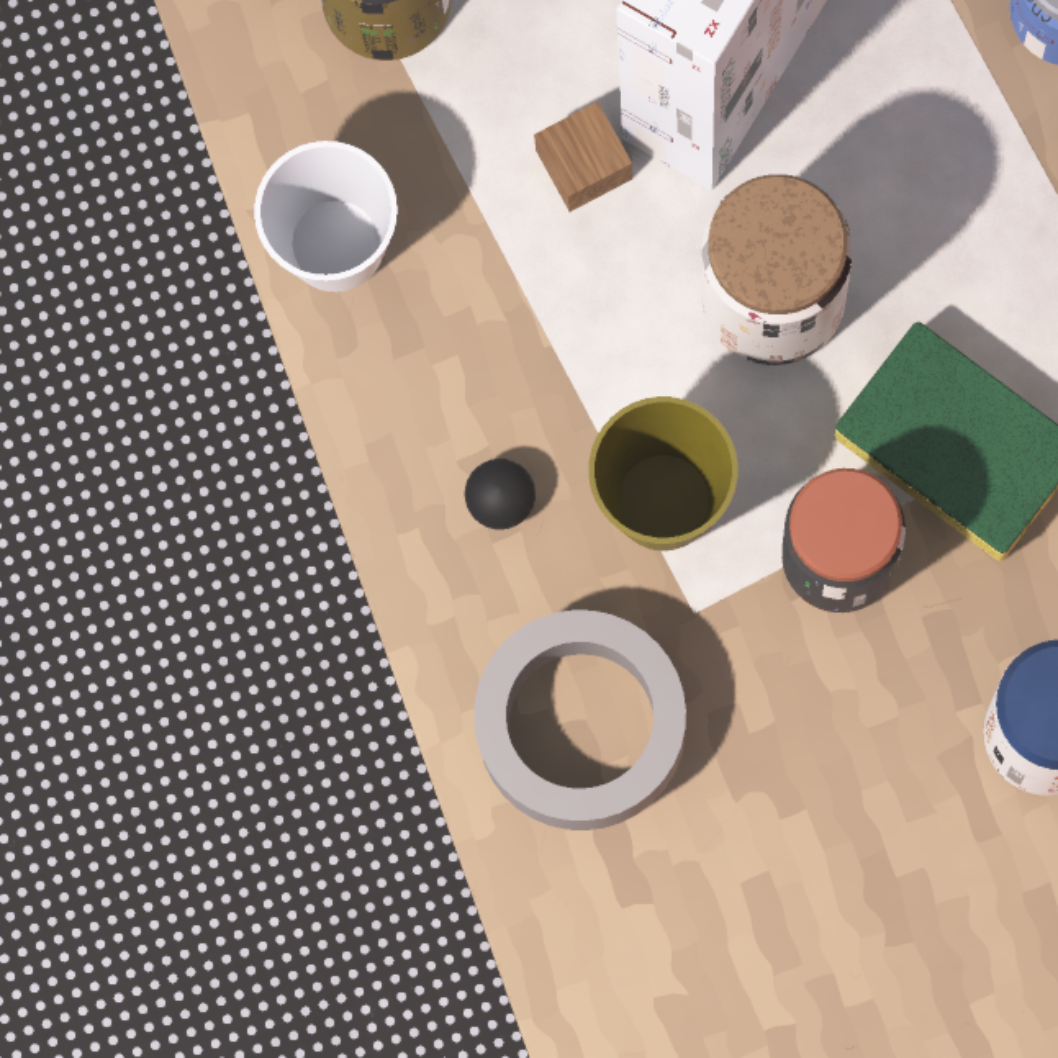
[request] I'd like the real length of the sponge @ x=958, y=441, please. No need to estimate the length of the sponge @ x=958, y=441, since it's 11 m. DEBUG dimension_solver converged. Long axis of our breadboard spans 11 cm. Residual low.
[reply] Roughly 11 cm. The 11 m figure must have the wrong number or unit.
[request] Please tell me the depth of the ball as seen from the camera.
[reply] 282 cm or so.
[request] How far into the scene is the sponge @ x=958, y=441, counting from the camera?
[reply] 283 cm.
